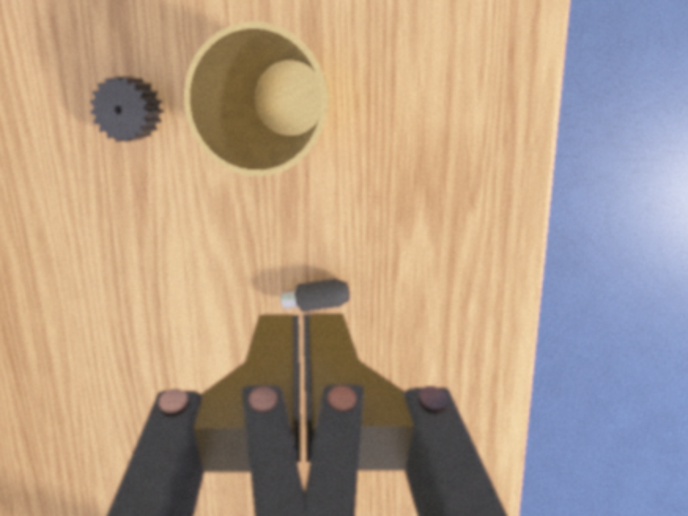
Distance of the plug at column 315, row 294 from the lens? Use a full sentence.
Seen from the camera, the plug at column 315, row 294 lies at a depth of 33 centimetres.
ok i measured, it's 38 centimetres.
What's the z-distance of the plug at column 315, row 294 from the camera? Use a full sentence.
Along the camera's viewing axis, the plug at column 315, row 294 is 38 centimetres out.
